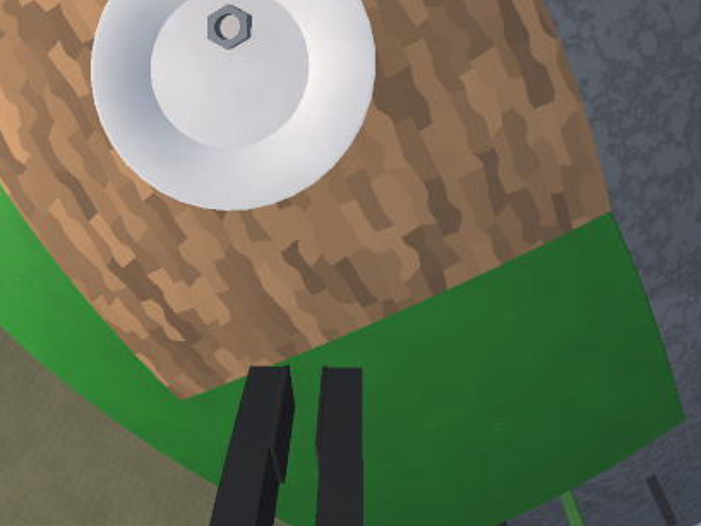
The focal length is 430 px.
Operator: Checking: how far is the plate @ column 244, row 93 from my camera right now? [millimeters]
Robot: 268 mm
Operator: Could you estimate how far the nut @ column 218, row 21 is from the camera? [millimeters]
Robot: 236 mm
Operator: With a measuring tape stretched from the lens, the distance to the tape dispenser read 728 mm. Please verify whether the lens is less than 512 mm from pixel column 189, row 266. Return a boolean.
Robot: true
